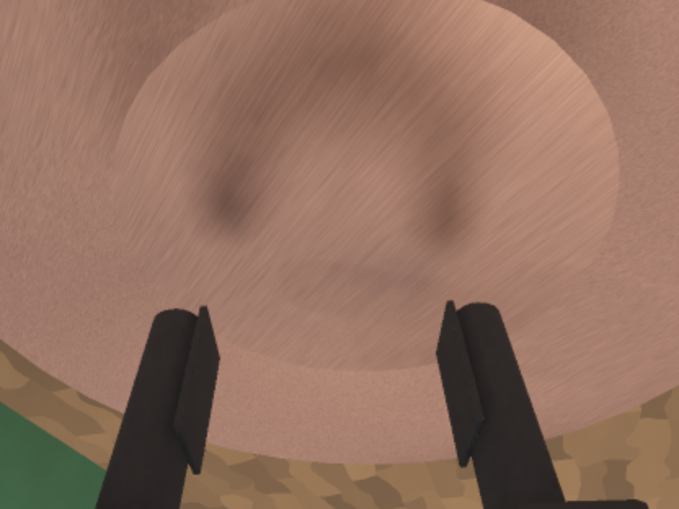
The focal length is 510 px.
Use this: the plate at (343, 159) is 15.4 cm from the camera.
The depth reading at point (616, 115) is 14.1 cm.
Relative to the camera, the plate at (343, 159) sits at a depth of 15.4 cm.
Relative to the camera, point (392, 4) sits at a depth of 12.2 cm.
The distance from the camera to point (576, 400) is 22.4 cm.
